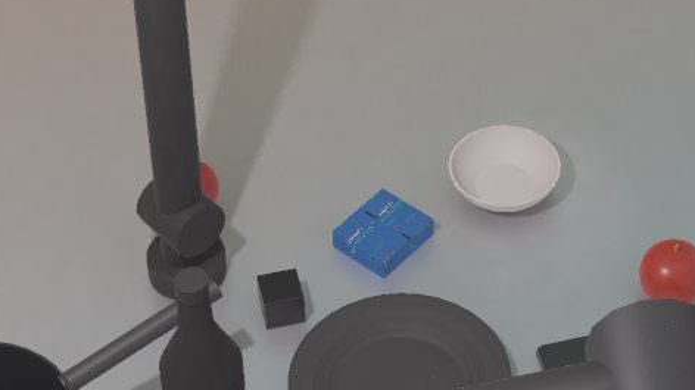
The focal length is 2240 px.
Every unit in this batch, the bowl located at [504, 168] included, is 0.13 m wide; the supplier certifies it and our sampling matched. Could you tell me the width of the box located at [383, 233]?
~0.09 m
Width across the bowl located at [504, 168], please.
0.13 m
